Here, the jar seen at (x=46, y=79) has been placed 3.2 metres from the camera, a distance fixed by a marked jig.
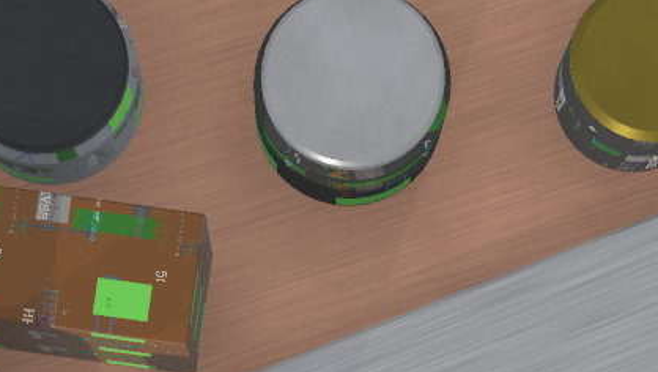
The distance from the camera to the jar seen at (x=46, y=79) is 3.2 metres.
